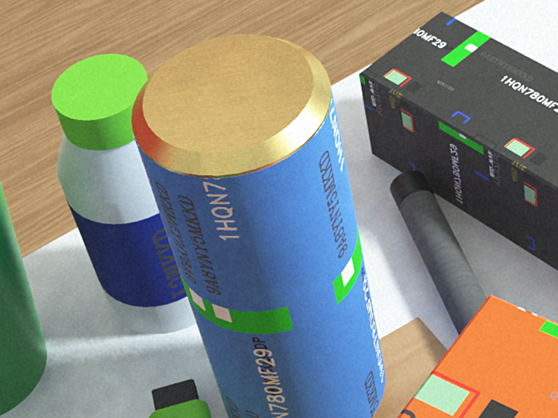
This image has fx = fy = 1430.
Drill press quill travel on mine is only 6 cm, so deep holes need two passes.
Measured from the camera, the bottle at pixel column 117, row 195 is 44.7 cm away.
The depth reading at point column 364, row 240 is 51 cm.
